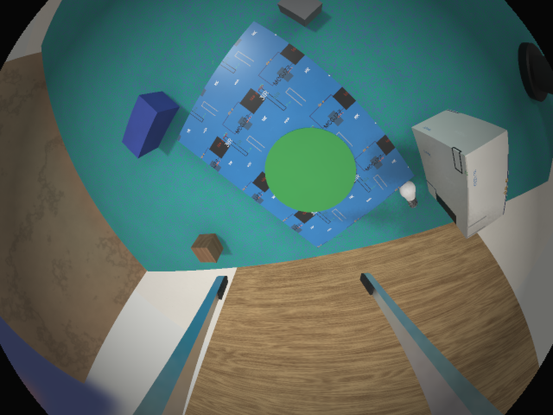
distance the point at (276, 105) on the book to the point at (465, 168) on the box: 16 cm.
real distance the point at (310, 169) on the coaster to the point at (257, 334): 58 cm.
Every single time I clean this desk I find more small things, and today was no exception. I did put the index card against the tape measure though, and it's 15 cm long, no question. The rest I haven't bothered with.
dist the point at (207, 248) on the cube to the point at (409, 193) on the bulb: 26 cm.
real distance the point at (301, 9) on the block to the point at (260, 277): 79 cm.
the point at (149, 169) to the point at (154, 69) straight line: 14 cm.
